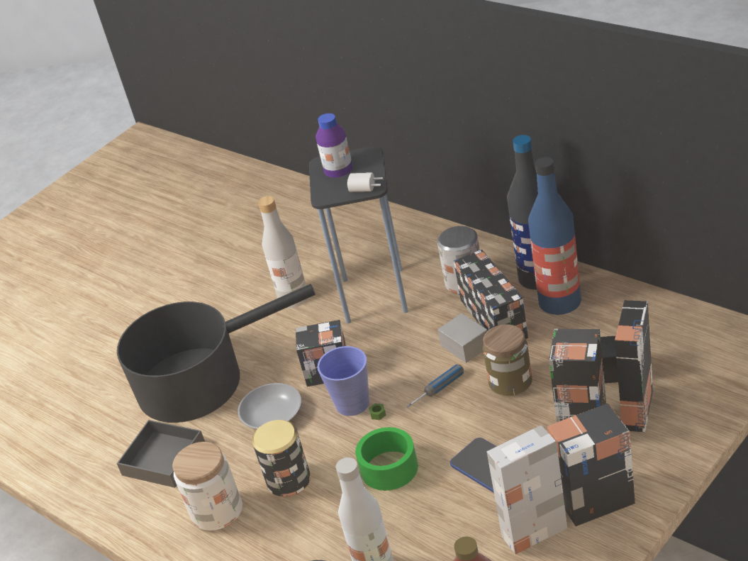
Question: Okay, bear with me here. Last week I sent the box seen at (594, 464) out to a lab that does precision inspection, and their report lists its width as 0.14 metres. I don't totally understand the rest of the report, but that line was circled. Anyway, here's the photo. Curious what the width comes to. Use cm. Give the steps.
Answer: Actual span = 14.0 cm (your figure)
So the width is 14.0 cm.
